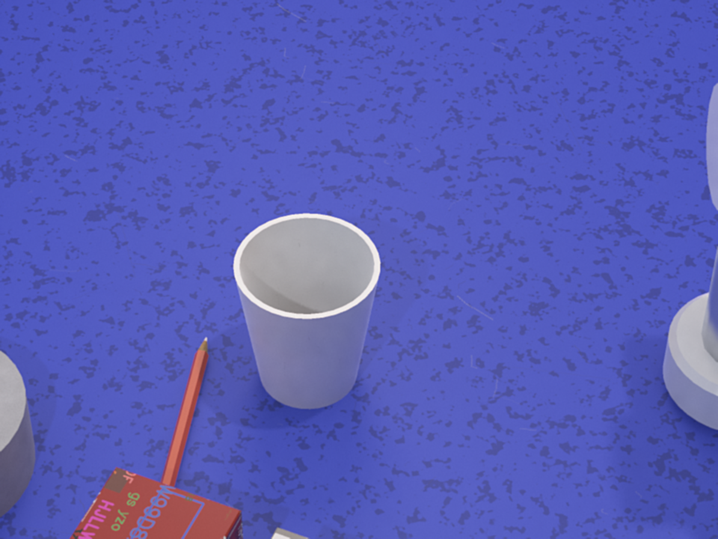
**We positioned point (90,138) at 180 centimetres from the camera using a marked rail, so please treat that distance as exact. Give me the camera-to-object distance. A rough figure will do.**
180 centimetres

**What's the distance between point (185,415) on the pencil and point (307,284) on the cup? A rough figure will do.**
14 centimetres

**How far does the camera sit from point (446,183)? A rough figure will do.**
176 centimetres

